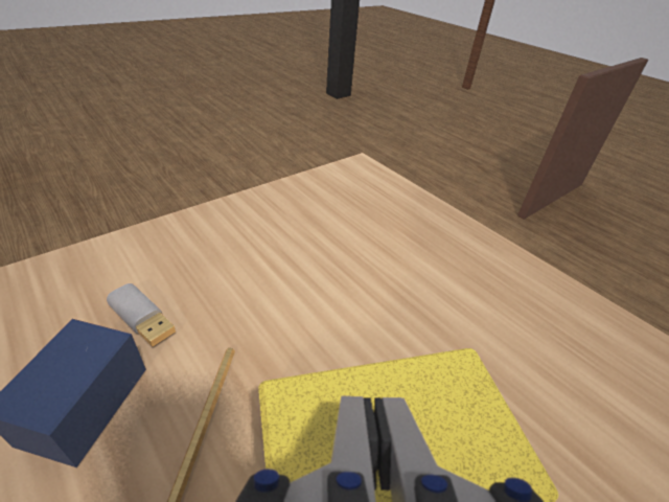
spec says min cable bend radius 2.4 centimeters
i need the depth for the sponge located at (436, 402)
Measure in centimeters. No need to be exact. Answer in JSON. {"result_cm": 14}
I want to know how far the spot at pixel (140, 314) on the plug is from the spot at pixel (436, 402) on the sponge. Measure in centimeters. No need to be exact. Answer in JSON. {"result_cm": 13}
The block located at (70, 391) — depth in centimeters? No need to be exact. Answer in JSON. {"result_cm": 13}
